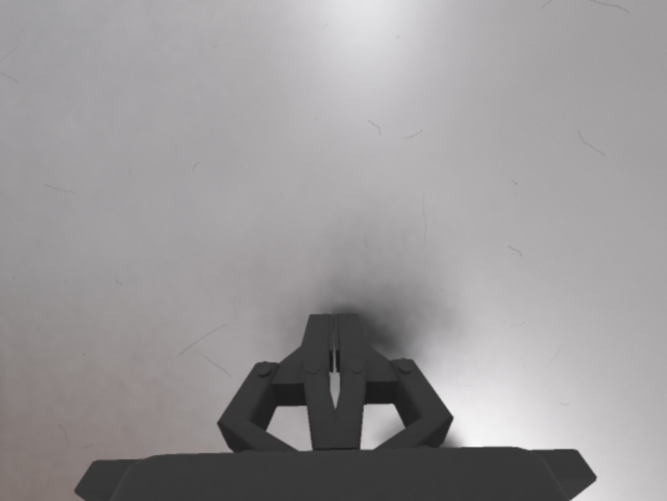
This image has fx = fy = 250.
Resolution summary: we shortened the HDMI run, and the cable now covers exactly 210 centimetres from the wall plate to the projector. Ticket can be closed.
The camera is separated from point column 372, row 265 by 11.1 centimetres.
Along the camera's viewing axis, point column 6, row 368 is 14.6 centimetres out.
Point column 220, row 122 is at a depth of 13 centimetres.
